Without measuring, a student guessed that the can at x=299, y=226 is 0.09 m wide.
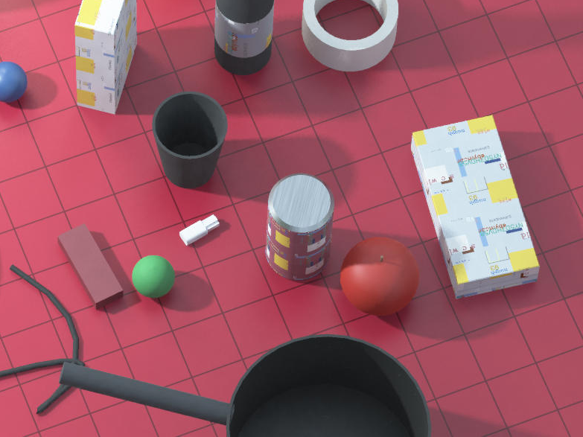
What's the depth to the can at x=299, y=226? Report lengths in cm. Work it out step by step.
Actual span ≈ 6.5 cm
Edge pixels: (266, 224), (332, 229)
Apparent span = √((332 - 266)² + (229 - 224)²) = 66 px
Focal length ≈ 4400 px
Depth = focal length × actual span / apparent span = 4400 × 6.5 / 66 = 433.3 cm
